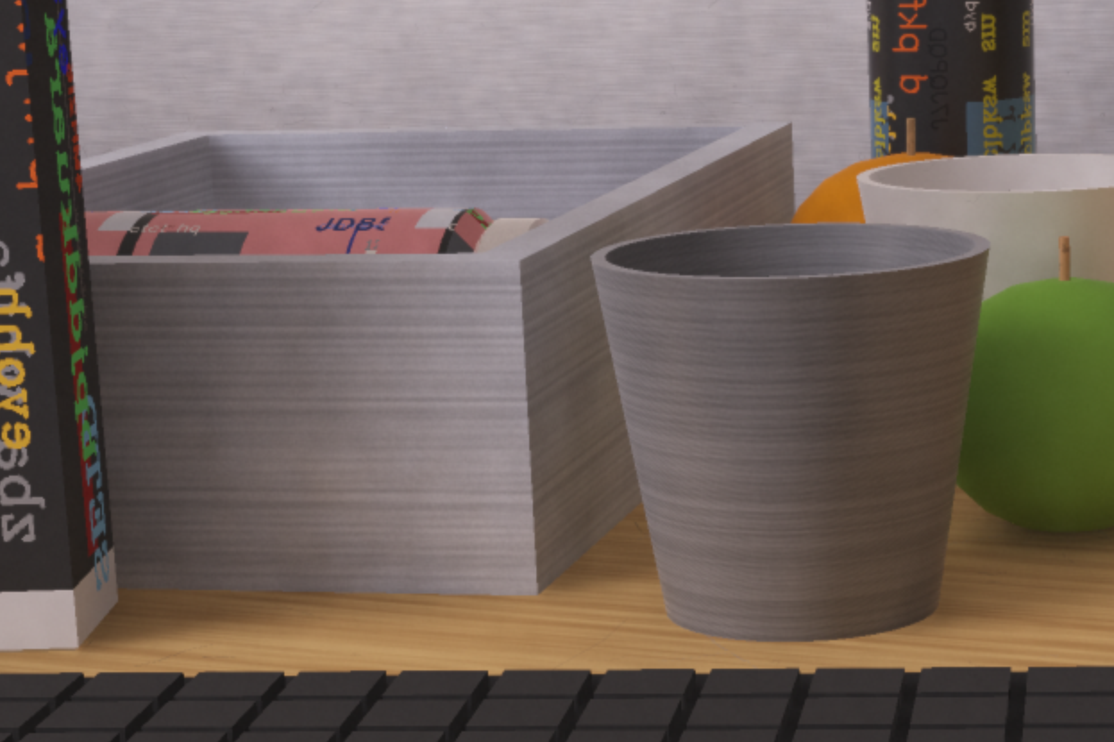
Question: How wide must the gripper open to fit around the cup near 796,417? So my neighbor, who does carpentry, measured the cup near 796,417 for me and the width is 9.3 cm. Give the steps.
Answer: True size = 9.3 cm (as stated)
There's nothing to calculate: the width is 9.3 cm.
